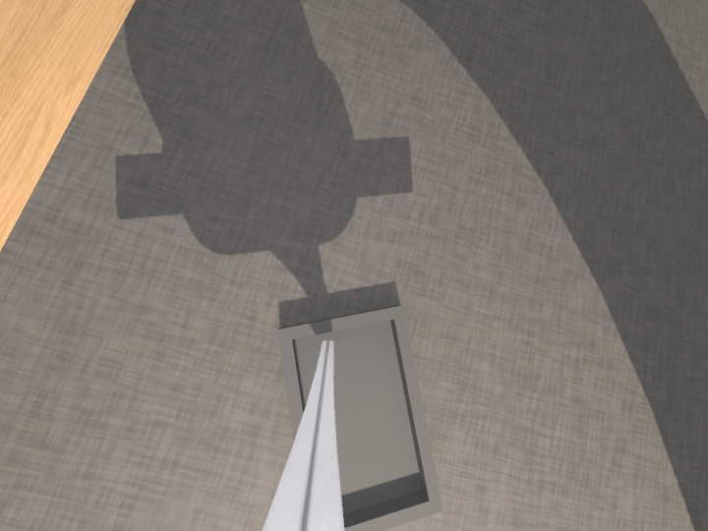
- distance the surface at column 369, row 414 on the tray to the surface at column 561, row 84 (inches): 9.9
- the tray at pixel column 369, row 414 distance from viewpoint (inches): 5.6
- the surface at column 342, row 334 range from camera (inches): 5.8
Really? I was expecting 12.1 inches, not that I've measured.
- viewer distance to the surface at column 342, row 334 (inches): 5.8
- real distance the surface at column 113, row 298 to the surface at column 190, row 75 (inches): 5
